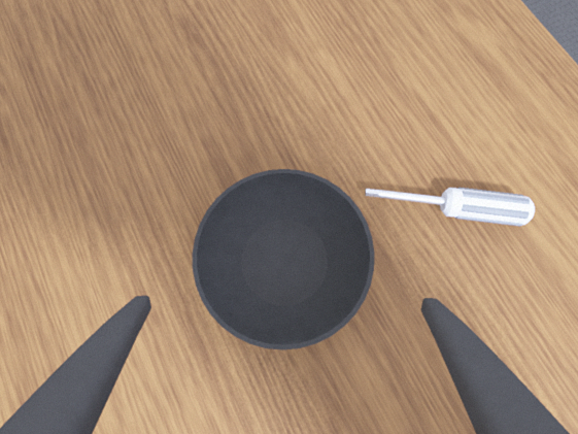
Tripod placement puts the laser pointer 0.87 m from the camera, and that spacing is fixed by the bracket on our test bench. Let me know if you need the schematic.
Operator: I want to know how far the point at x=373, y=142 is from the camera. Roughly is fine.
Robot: The point at x=373, y=142 sits 0.31 m from the camera.
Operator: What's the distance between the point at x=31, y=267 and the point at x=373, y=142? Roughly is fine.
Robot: Going straight from the point at x=31, y=267 to the point at x=373, y=142 covers 0.28 m.
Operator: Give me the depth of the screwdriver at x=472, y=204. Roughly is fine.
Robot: Seen from the camera, the screwdriver at x=472, y=204 lies at a depth of 0.27 m.
